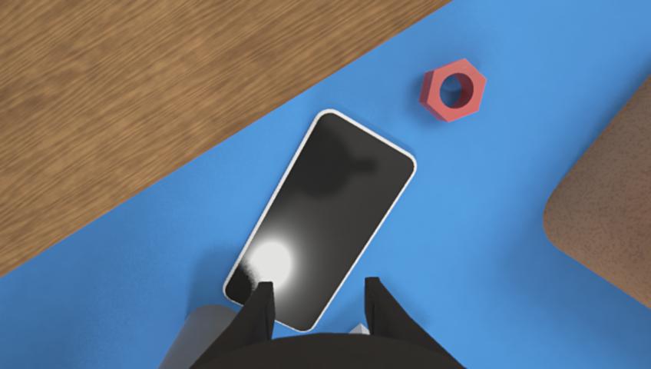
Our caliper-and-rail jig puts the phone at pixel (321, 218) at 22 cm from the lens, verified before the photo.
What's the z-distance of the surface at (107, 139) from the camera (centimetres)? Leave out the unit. 113.3
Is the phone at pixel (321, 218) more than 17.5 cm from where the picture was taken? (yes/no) Yes
